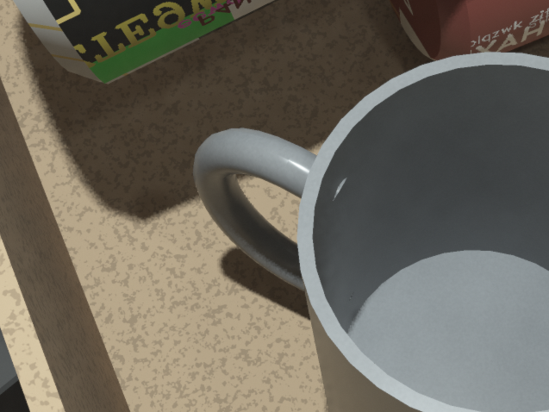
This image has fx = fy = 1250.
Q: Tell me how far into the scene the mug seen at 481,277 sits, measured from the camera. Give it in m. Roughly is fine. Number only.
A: 0.34
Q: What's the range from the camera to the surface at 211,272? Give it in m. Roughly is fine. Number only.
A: 0.35
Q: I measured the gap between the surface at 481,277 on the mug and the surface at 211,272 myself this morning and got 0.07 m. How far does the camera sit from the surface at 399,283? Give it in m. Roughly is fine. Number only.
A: 0.32
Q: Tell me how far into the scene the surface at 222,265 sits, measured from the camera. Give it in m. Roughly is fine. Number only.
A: 0.33
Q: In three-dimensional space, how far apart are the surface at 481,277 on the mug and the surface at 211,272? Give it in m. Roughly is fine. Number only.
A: 0.07
